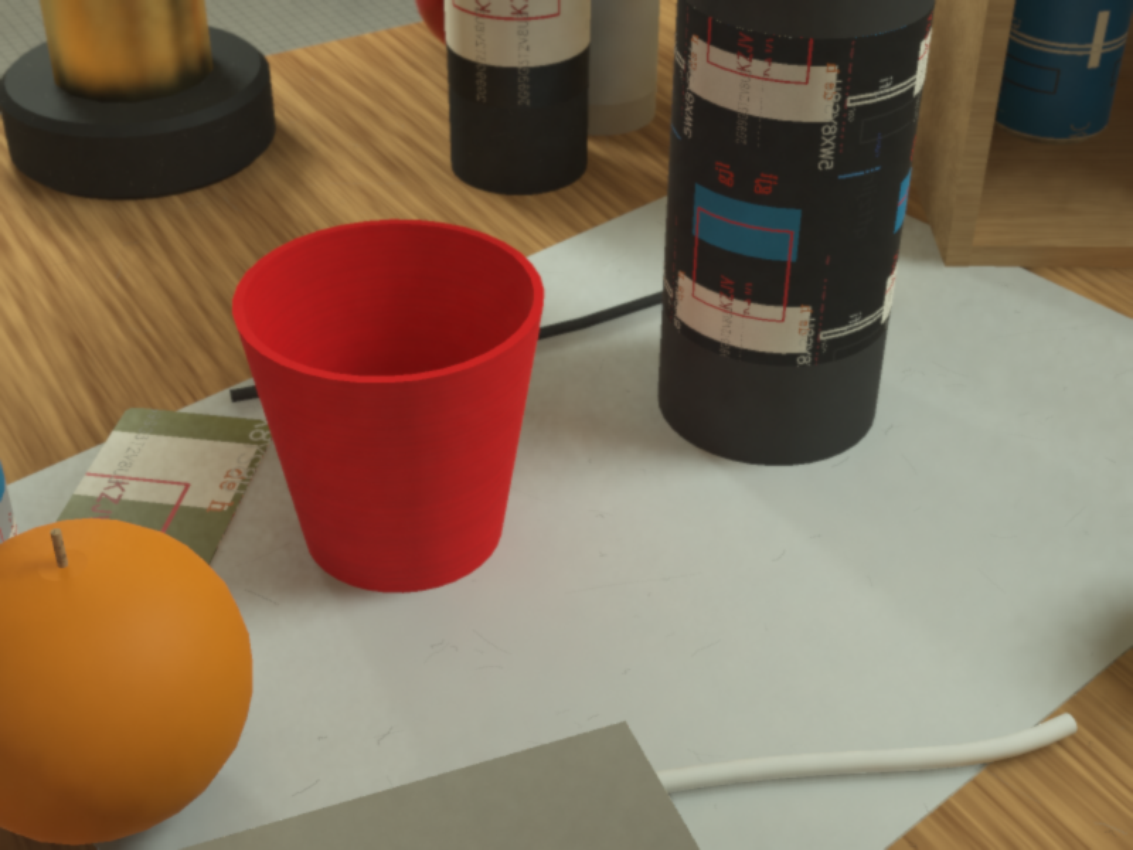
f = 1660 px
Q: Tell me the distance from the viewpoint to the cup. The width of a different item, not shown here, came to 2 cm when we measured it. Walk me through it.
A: Physical span ≈ 7.8 cm
Endpoints: (273, 442), (532, 359)
Span in the image = √((532 − 273)² + (442 − 359)²) = 272 px
Depth = focal length × physical span / span in the image = 1660 × 7.8 / 272 = 47.6 cm
